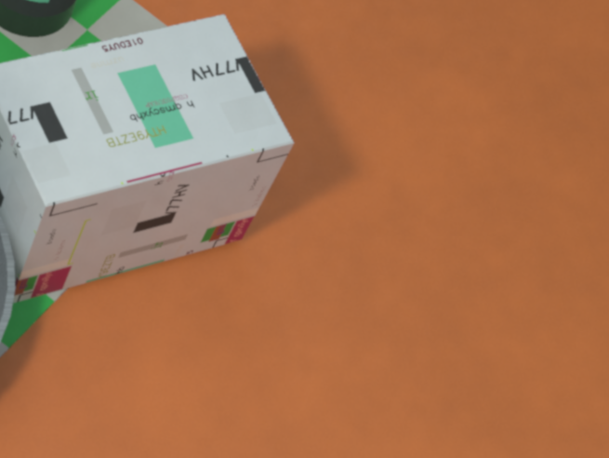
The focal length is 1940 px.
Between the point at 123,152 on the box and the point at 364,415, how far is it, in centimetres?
16
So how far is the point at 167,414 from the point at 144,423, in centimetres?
1.1
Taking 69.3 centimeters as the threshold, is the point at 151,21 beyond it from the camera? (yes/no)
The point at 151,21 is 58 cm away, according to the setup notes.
no
